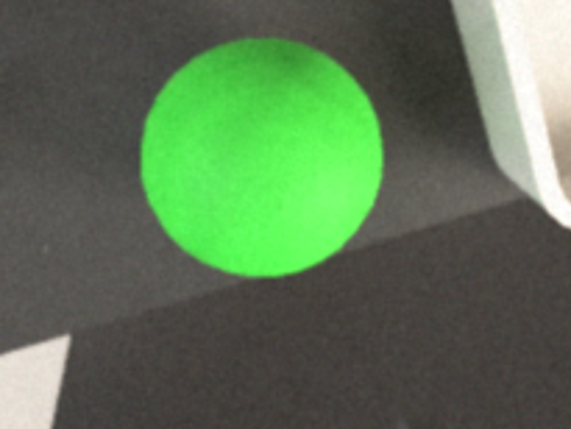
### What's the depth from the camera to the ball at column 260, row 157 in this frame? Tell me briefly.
17.1 centimetres, roughly.

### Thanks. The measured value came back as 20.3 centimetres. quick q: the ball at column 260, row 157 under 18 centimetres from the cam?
no

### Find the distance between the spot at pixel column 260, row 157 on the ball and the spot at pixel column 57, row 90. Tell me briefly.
I get 10.3 centimetres.

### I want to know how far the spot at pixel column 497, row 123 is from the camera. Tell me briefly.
It's 28 centimetres away.

